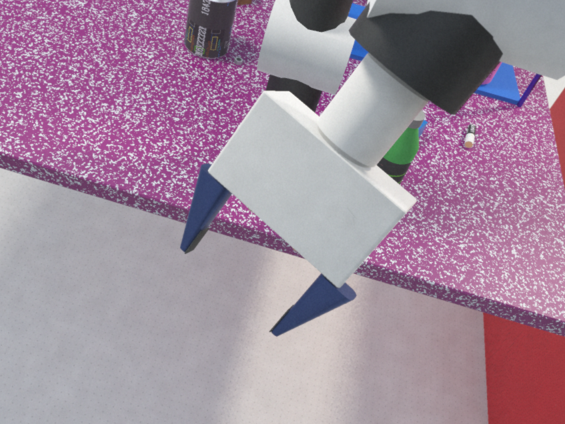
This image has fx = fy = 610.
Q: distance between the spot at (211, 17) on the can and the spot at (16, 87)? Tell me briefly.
They're about 0.302 metres apart.
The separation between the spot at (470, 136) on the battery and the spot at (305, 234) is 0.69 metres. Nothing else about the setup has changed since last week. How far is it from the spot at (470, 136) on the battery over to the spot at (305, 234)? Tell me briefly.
I get 0.69 metres.
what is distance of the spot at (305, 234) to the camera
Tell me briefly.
0.308 metres from the camera.
